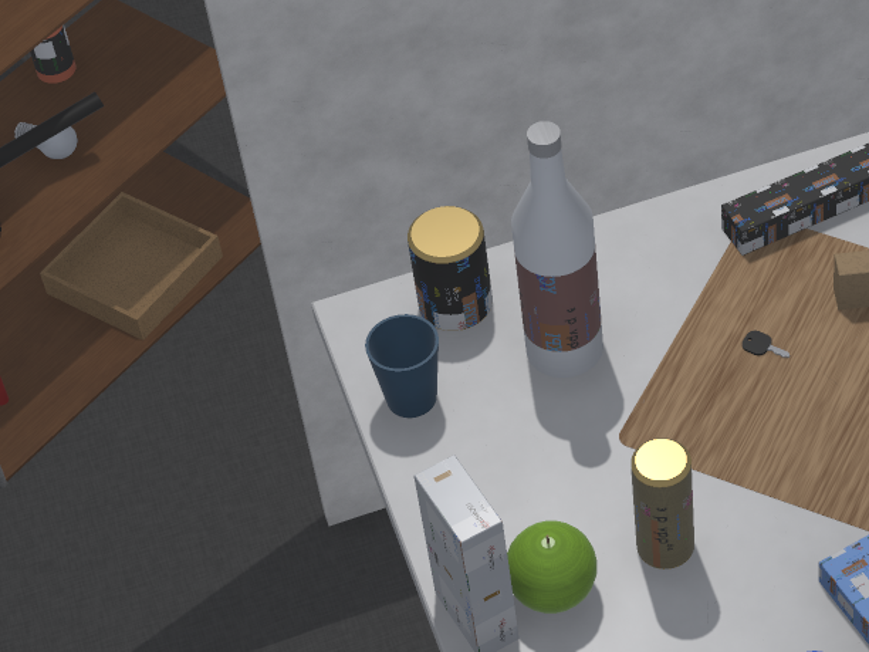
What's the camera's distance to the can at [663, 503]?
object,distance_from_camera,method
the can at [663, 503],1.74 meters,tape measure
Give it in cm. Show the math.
Distance ≈ 174.0 cm (as stated)
No estimate is needed, so the answer is 174.0 cm.
